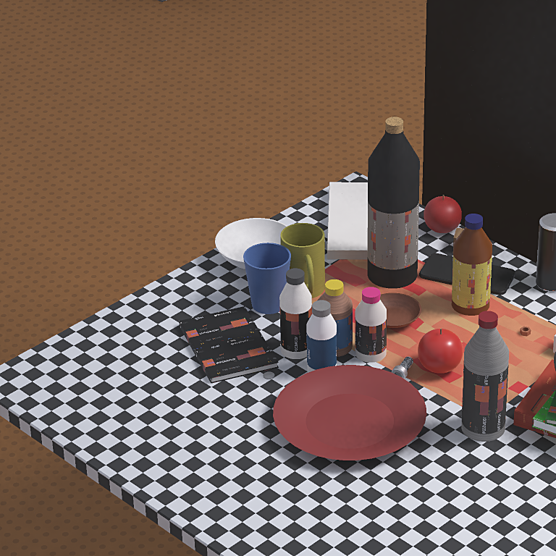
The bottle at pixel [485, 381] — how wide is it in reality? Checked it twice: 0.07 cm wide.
0.07 cm can't be right. It looks like about 0.07 m.
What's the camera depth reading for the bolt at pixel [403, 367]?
roughly 3.45 m
